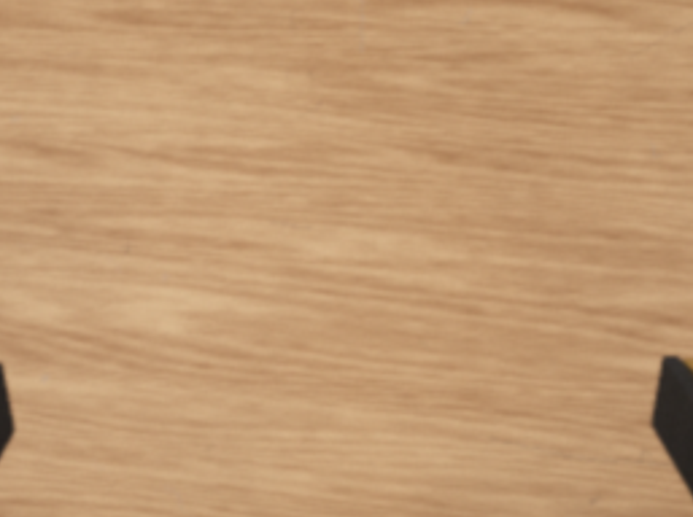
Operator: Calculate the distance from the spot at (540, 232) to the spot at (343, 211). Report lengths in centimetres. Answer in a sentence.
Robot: The distance from the spot at (540, 232) to the spot at (343, 211) is 7 cm.
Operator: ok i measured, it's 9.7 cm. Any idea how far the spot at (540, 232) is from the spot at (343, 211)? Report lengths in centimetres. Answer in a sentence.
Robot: The spot at (540, 232) and the spot at (343, 211) are 9.7 cm apart.
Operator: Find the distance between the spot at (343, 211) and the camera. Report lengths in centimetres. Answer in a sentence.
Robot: Seen from the camera, the spot at (343, 211) lies at a depth of 43.8 cm.
